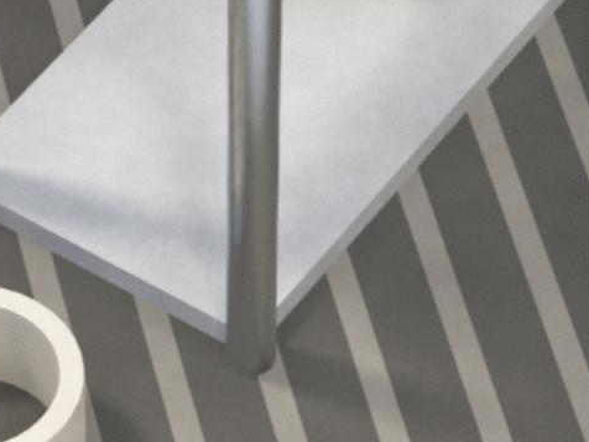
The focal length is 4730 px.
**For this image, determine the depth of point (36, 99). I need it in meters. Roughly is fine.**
2 m.

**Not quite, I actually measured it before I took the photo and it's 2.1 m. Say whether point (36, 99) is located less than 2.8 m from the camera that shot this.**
Yep.

